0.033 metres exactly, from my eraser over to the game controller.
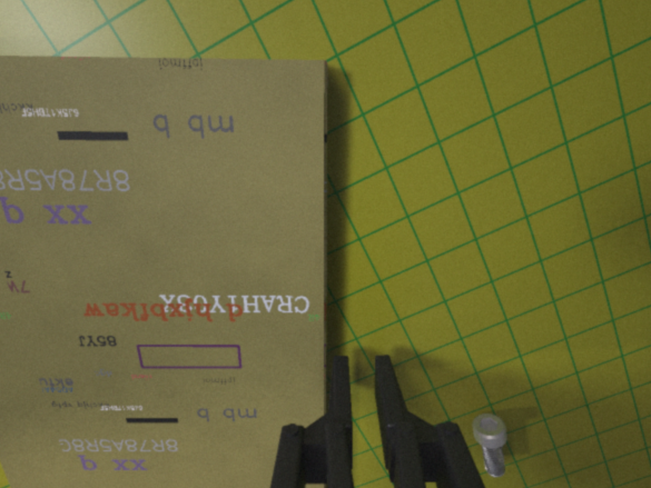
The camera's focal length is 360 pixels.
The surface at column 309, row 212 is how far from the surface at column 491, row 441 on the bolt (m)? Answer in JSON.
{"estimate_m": 0.142}
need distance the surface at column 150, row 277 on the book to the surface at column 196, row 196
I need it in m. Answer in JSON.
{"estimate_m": 0.041}
